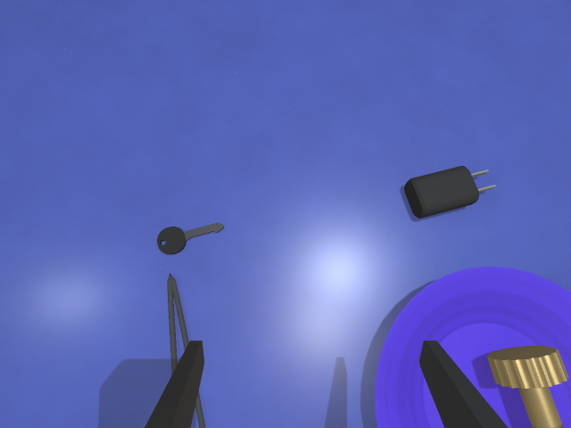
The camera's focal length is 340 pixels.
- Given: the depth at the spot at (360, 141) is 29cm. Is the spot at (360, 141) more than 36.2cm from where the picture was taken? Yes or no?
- no
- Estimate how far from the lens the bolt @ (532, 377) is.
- That's 20.1cm.
